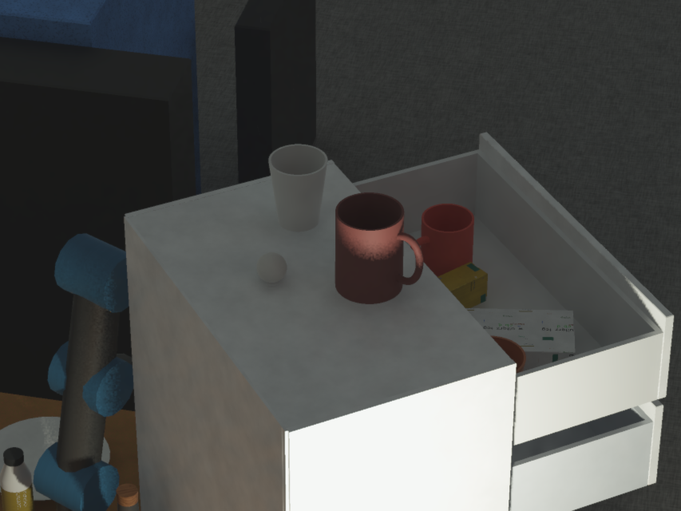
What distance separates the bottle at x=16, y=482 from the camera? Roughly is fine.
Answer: approx. 12 feet
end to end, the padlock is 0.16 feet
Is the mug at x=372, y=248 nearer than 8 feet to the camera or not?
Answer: no
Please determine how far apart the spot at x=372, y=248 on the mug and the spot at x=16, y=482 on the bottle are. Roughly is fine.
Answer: approx. 3 feet
